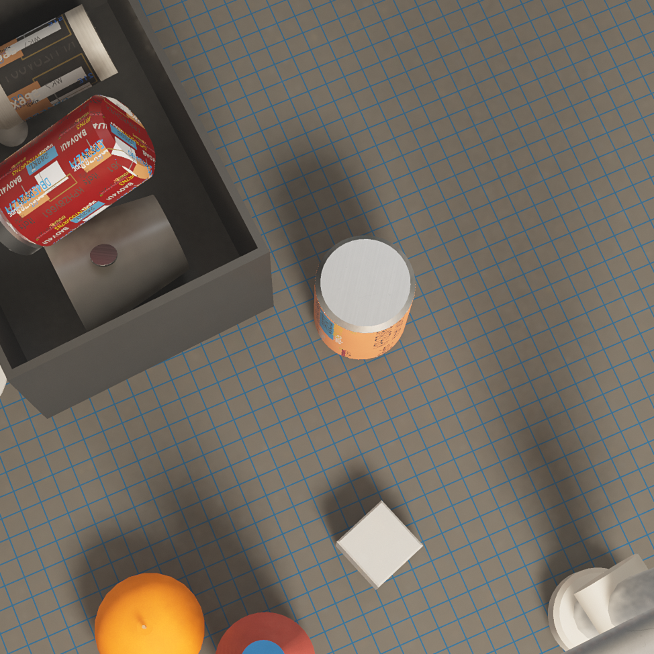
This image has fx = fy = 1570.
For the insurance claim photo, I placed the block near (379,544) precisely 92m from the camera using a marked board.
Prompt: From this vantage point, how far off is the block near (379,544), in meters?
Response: About 1.173m, going by the photo. Is 92m a typo?

